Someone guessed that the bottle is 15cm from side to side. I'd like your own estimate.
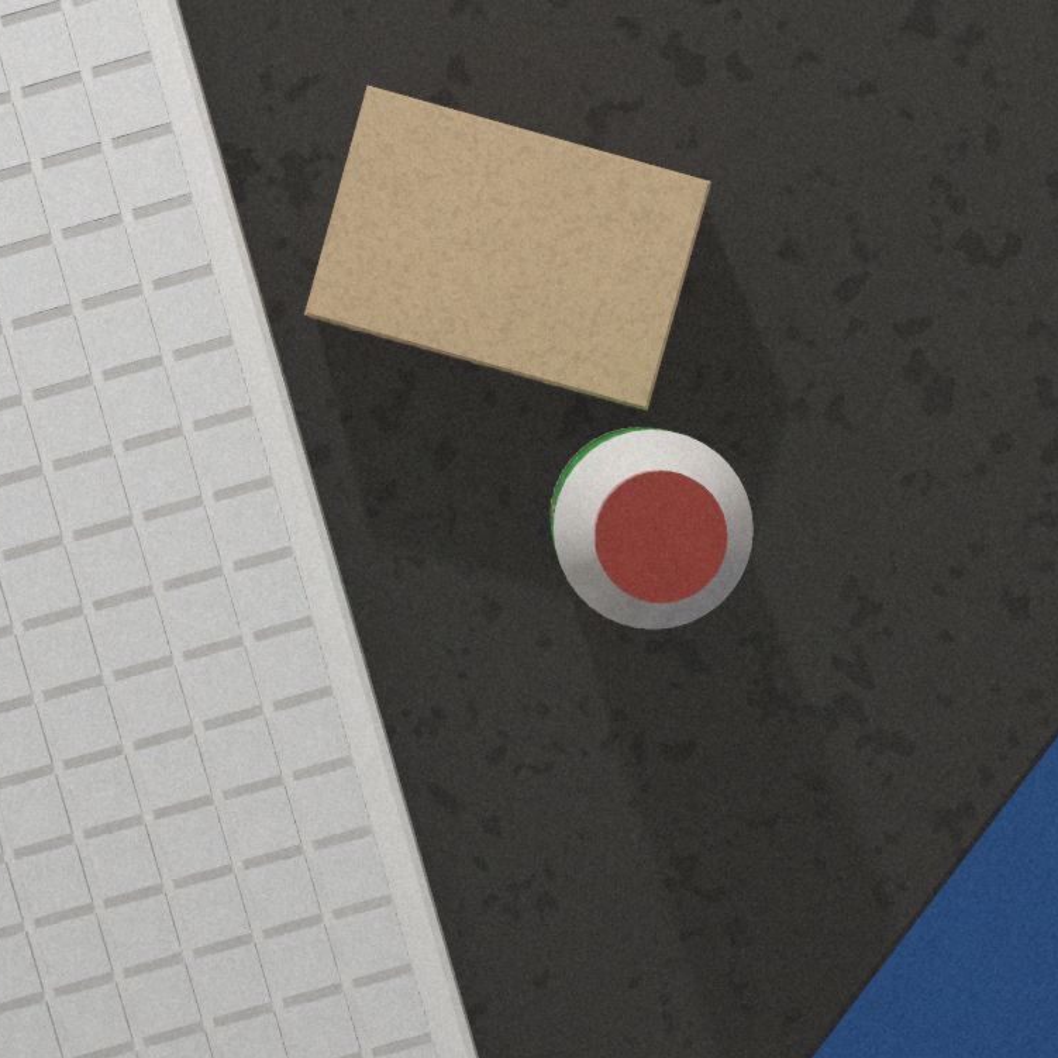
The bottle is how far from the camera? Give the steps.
Real size: about 4.7 cm
Opposite edges: (557, 553), (748, 499)
Apparent size = sqrt((748 - 557)^2 + (553 - 499)^2) = 198 px
Focal length: about 3230 px
Depth = focal length * real size / apparent size = 3230 * 4.7 / 198 = 76.7 cm
